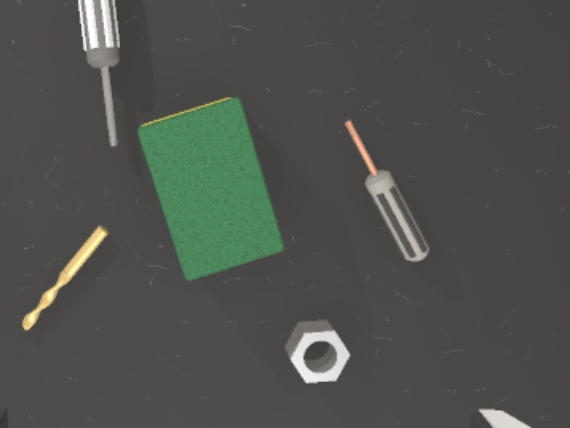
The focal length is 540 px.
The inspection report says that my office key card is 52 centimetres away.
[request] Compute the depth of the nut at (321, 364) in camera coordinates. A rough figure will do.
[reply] It's roughly 36 centimetres from the lens.
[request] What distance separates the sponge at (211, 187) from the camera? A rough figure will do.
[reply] Approximately 29 centimetres.
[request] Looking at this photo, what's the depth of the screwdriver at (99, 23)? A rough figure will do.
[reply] The screwdriver at (99, 23) sits about 28 centimetres away.
